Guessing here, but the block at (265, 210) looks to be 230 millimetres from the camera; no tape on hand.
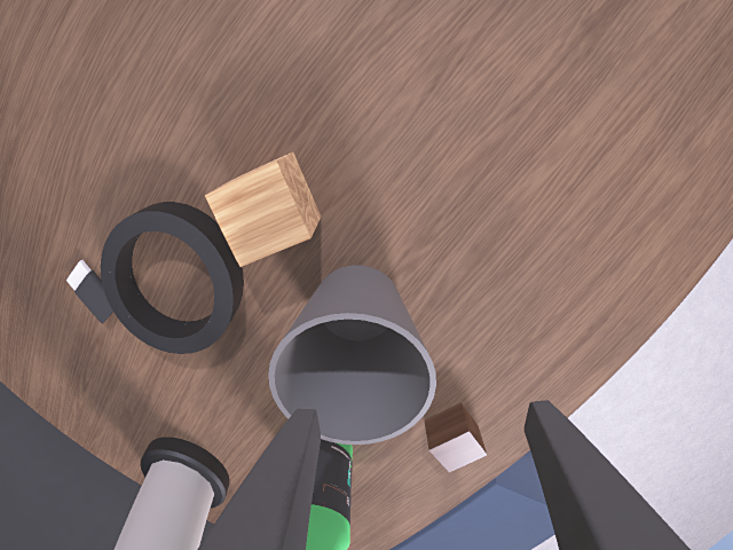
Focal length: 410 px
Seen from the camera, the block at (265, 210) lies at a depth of 206 millimetres.
